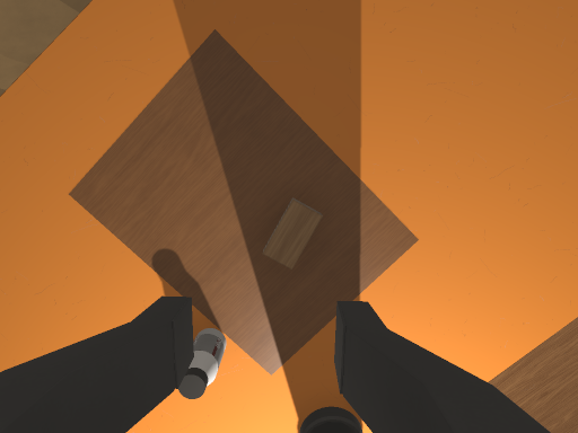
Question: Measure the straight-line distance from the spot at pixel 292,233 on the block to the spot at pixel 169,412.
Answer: 316 mm.

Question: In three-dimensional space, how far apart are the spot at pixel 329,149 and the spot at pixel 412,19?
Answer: 175 mm.

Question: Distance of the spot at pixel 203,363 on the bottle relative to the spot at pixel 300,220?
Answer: 199 mm.

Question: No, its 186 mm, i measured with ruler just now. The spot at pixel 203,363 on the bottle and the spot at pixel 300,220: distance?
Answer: 186 mm.

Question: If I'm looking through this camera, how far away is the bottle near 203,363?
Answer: 358 mm.

